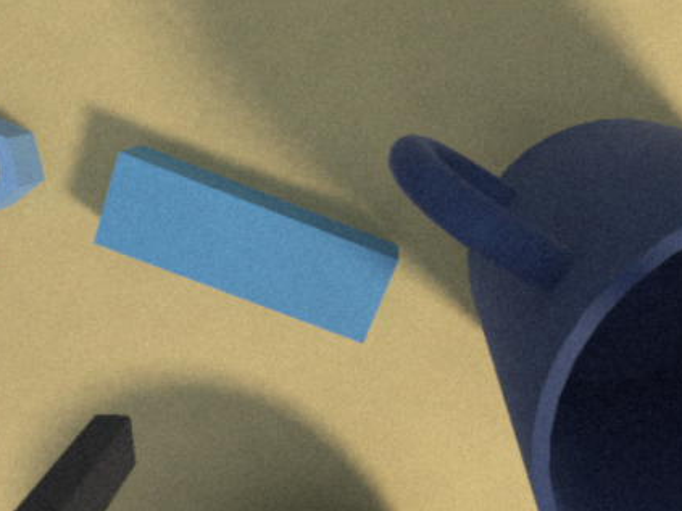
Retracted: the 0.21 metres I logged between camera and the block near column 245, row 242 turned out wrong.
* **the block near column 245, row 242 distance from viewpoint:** 0.182 metres.
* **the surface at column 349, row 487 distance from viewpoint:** 0.225 metres.
